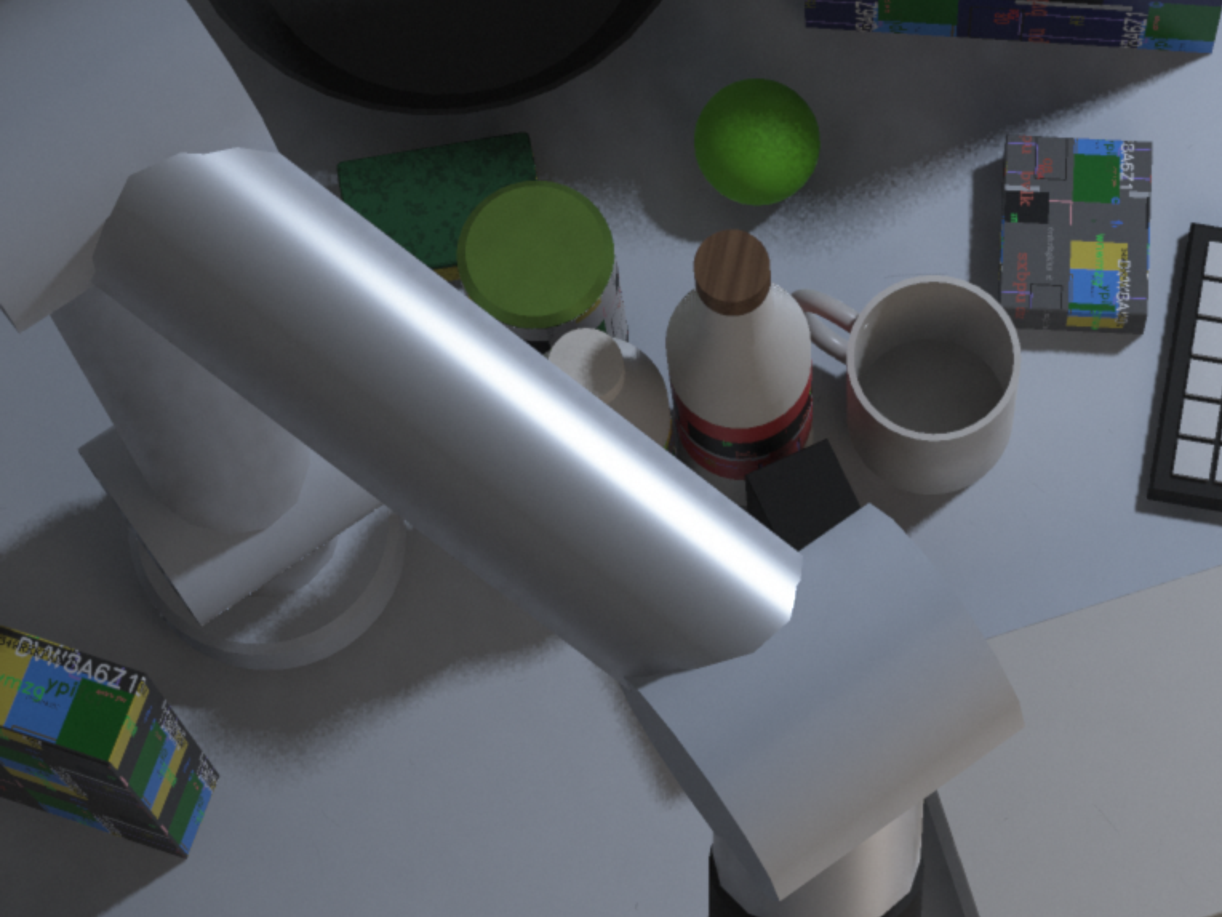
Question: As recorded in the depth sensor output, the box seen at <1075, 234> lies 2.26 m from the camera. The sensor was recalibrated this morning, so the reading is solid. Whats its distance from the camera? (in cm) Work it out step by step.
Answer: Distance ≈ 226.0 cm (given)
No estimate is needed, so the answer is 226.0 cm.
